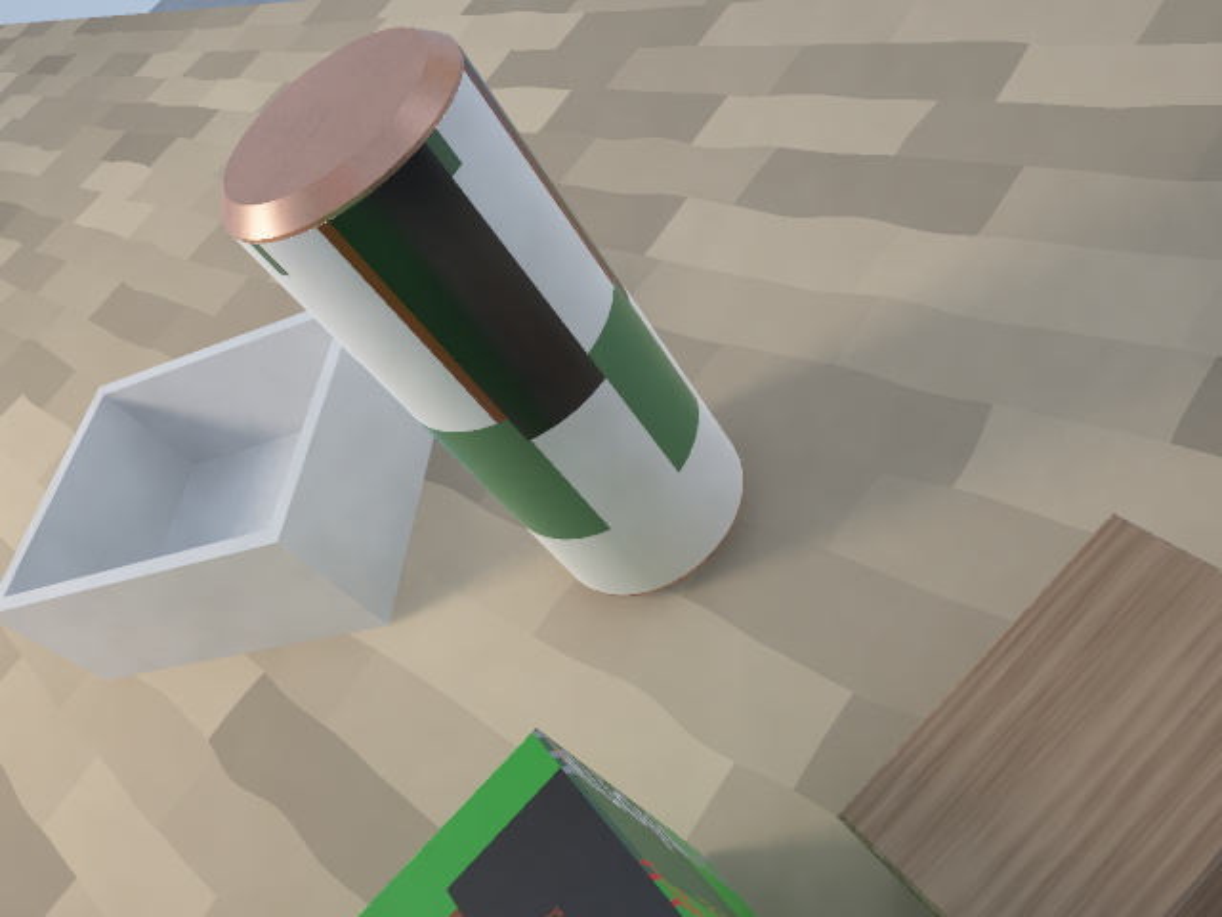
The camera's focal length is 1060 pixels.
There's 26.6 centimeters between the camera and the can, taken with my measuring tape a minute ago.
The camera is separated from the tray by 53.5 centimeters.
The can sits 26.6 centimeters from the camera.
